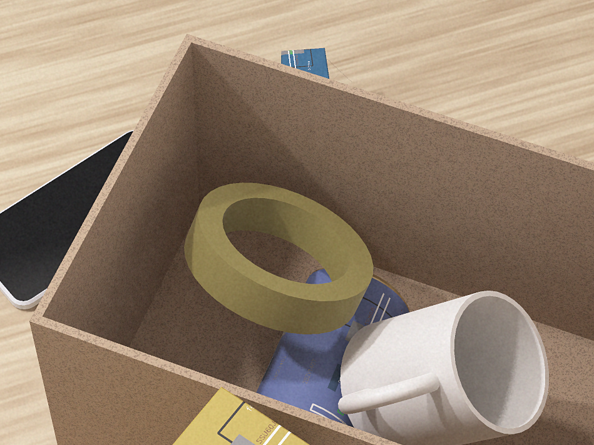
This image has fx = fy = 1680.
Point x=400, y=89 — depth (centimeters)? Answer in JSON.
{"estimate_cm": 113.9}
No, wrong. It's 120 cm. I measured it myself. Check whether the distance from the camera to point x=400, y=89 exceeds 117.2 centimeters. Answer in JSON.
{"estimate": true}
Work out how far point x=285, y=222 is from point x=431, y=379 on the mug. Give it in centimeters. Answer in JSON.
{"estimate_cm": 16}
